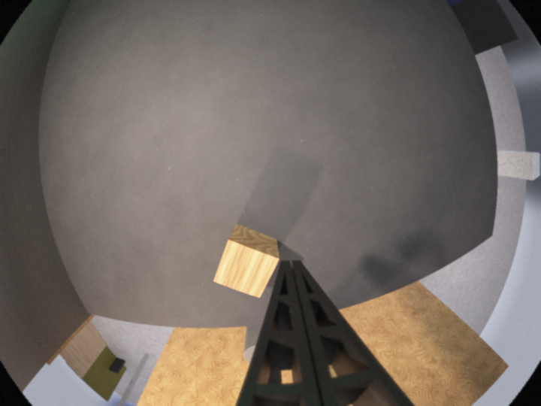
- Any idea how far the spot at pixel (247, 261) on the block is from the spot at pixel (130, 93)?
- roughly 0.307 m
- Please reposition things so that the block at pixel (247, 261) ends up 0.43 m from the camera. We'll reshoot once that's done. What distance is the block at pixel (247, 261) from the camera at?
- roughly 0.206 m
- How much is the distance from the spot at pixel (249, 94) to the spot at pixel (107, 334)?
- roughly 2.89 m
